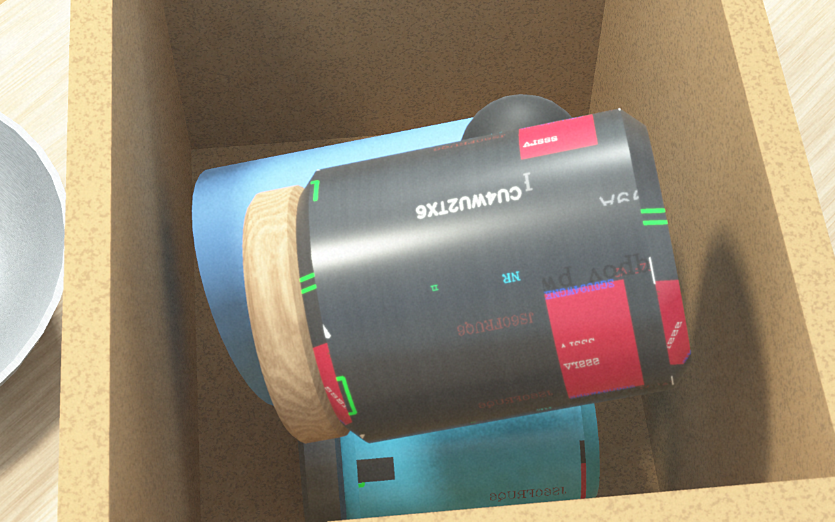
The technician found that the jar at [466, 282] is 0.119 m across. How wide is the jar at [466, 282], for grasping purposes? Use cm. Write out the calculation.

Real size = 11.9 cm, as given
Answer: 11.9 cm
